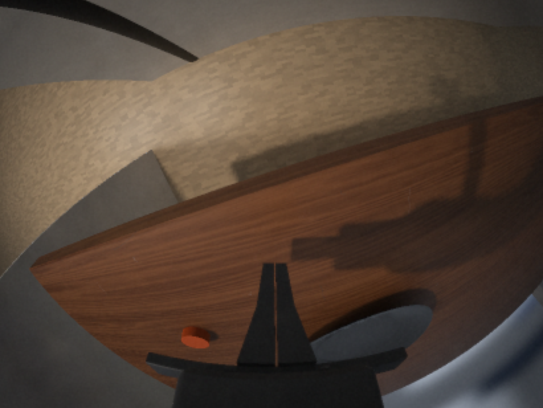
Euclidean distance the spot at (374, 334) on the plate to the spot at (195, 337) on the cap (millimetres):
215
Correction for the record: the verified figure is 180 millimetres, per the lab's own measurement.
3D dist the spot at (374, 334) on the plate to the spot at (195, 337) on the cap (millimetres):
180
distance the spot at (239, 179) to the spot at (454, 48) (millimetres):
1075
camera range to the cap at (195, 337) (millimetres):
158
